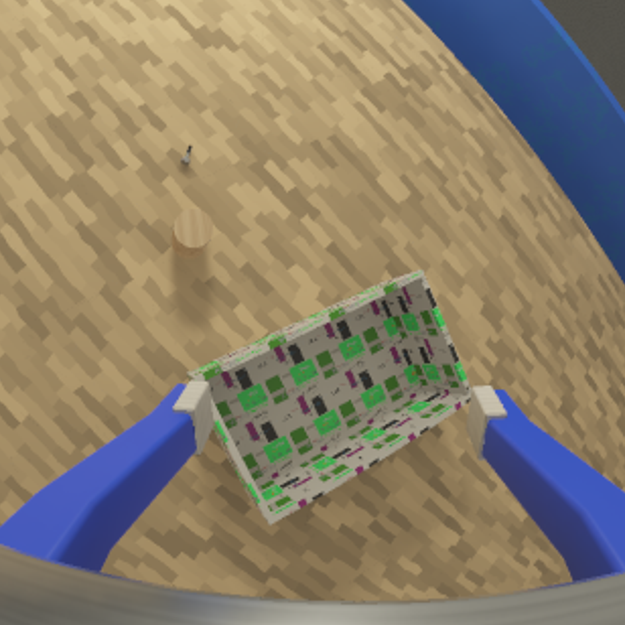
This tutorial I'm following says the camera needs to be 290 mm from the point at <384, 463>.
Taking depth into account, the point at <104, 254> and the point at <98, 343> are 80 mm apart.
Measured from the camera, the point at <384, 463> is 475 mm away.
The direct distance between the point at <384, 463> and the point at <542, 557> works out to 303 mm.
